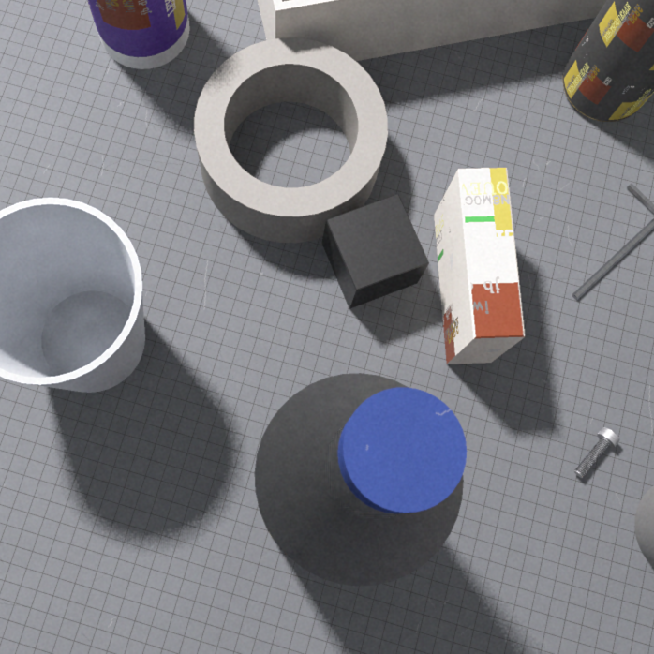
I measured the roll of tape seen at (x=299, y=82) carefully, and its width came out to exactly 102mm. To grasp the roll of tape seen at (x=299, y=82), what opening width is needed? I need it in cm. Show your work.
Real span = 10.2 cm (your figure)
No estimate is needed, so the answer is 10.2 cm.
